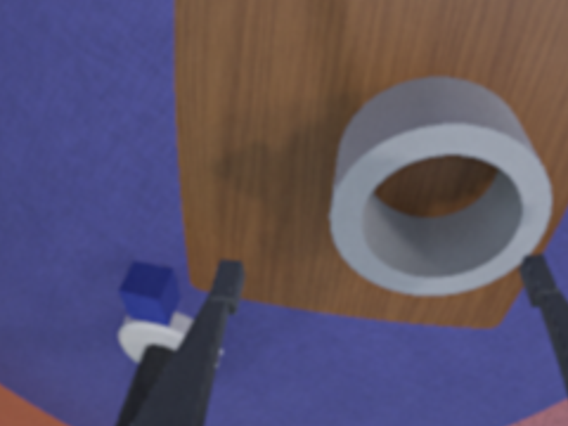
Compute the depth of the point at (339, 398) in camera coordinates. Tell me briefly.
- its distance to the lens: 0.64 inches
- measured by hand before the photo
Roughly 16.6 inches. The 0.64 inches figure must have the wrong number or unit.
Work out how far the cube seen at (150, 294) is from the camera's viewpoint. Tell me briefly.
That's 12.1 inches.
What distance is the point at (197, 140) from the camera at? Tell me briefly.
It's roughly 9.9 inches from the lens.
